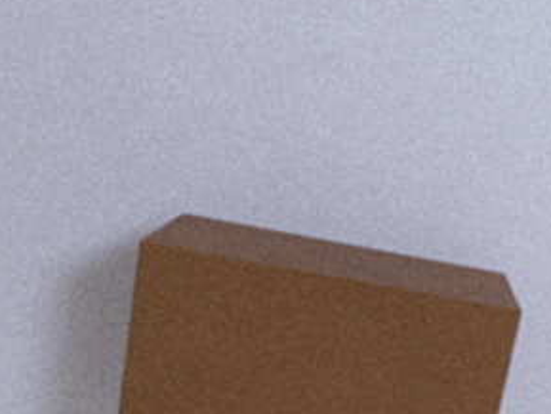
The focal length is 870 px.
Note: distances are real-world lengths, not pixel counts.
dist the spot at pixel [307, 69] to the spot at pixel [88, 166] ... 7.2cm
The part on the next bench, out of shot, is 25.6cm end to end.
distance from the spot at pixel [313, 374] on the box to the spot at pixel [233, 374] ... 2.1cm
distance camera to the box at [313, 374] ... 22.3cm
